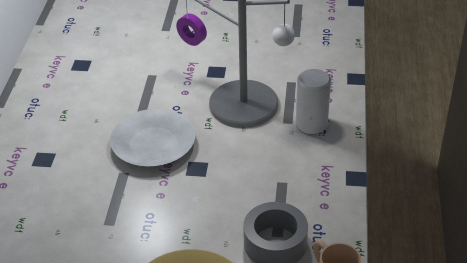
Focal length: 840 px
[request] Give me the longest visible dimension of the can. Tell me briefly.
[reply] That's around 0.13 m.
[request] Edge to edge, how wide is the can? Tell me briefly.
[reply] roughly 0.06 m
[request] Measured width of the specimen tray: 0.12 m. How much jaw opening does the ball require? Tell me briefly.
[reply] My estimate is 0.04 m.
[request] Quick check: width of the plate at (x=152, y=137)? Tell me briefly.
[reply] It measures about 0.17 m.
